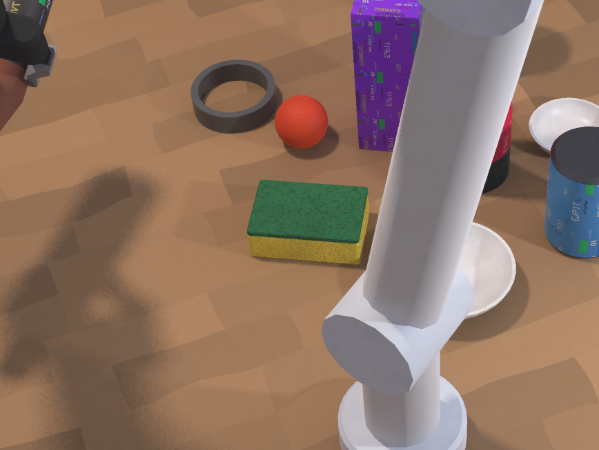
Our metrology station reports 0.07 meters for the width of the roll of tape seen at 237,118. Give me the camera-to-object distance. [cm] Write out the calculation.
Actual size = 7.0 cm (given)
Edges: (192, 102), (275, 90)
Apparent size = √((275 - 192)² + (102 - 90)²) = 84 px
Focal length ≈ 1380 px
Depth = focal length × actual size / apparent size = 1380 × 7.0 / 84 = 115.0 cm
